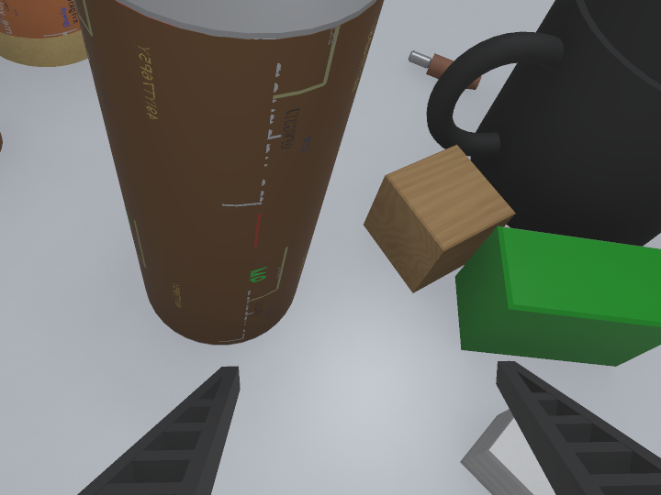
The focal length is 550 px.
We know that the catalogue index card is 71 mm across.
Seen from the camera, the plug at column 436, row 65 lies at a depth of 265 mm.
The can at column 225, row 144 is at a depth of 95 mm.
